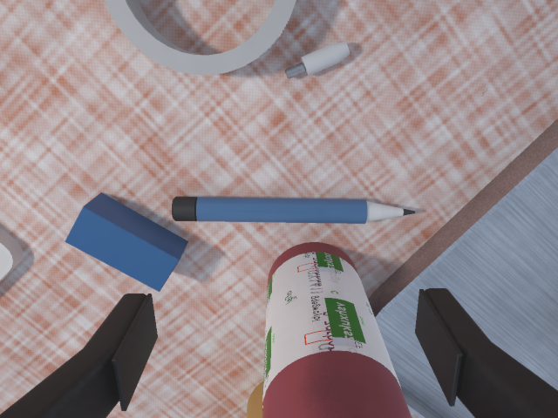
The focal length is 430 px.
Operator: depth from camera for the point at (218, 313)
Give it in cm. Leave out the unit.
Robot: 29
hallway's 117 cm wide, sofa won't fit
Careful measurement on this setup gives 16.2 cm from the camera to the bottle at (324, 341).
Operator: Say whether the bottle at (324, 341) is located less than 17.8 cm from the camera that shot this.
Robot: Yes.
